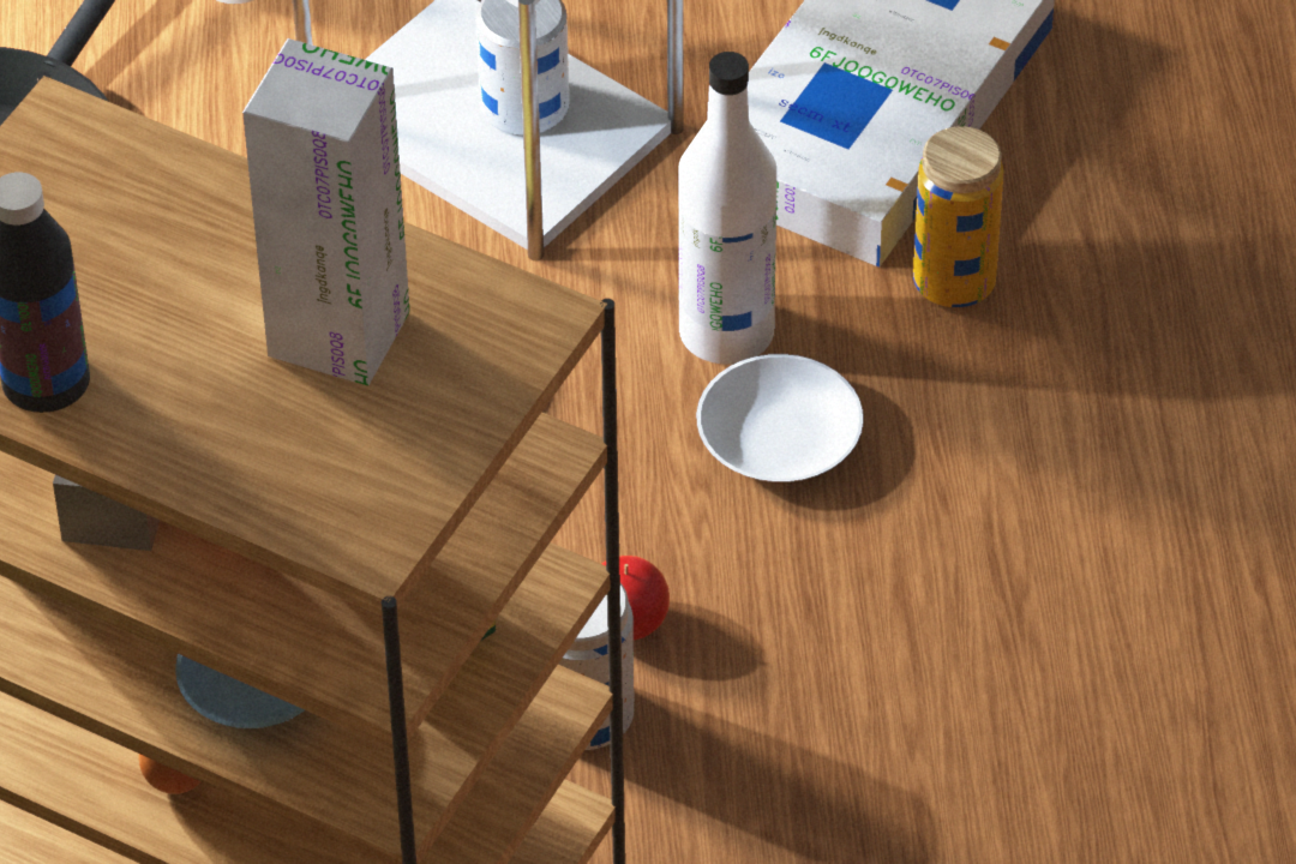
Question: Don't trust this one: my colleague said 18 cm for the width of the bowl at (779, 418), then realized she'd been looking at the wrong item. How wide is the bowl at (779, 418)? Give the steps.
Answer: Depth ~ 381.6 cm
Opposite edges: (697, 418), (862, 418)
Apparent size = 862 - 697 = 165 px
Focal length ~ 4860 px
Physical size = depth * apparent size / focal length = 381.6 * 165 / 4860 = 13.0 cm
